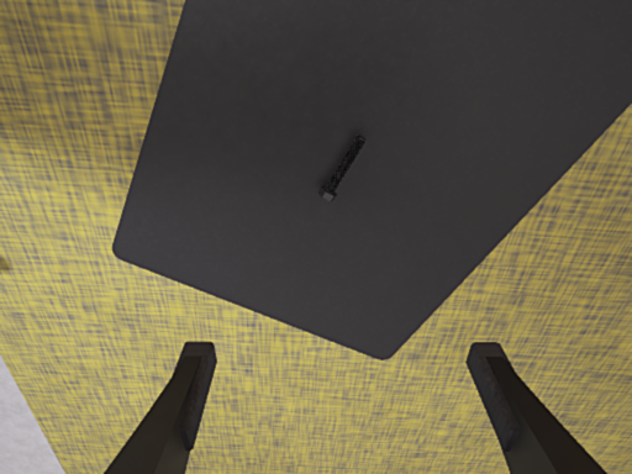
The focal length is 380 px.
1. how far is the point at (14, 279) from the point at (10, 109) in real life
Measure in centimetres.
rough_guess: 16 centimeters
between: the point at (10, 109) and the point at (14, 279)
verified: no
about 12.7 centimeters
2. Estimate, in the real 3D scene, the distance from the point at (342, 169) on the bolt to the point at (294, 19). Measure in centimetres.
about 7.8 centimeters
